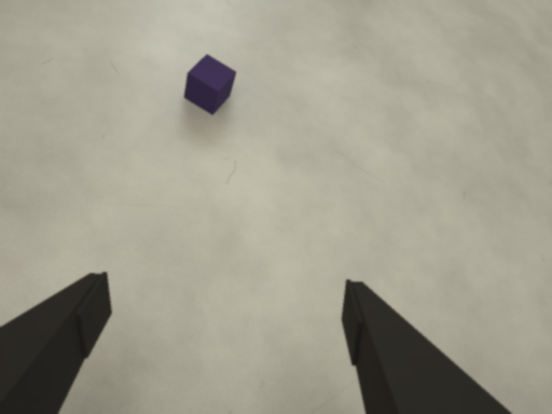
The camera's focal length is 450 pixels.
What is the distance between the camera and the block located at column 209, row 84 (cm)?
25
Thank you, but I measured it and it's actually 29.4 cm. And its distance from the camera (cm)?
29.4
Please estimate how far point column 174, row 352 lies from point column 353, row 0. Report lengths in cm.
36.1
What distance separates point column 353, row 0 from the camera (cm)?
42.9
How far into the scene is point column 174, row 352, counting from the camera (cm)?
23.1
